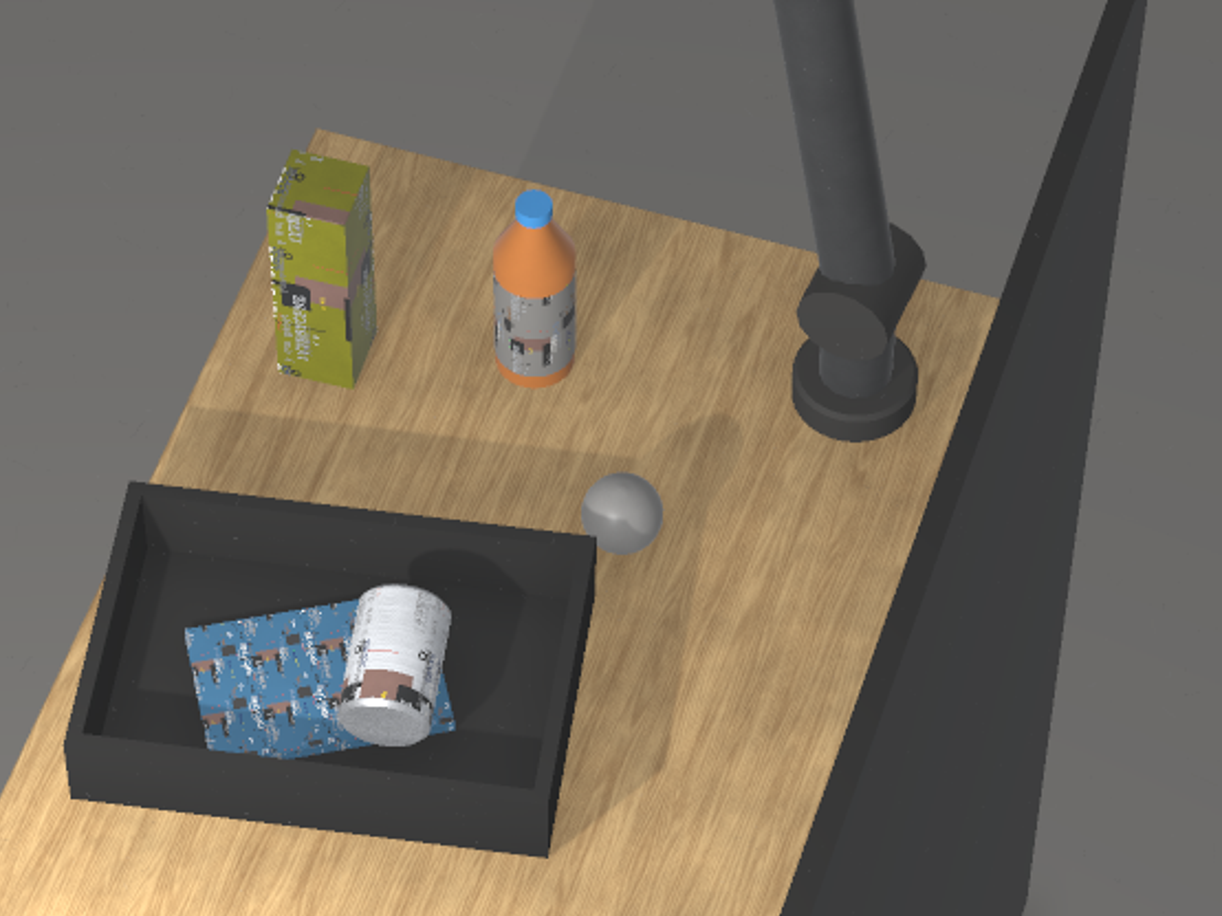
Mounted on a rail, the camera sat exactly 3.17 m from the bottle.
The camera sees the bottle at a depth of 3.17 m.
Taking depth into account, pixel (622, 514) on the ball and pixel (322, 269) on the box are 0.24 m apart.
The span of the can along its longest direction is 0.09 m.
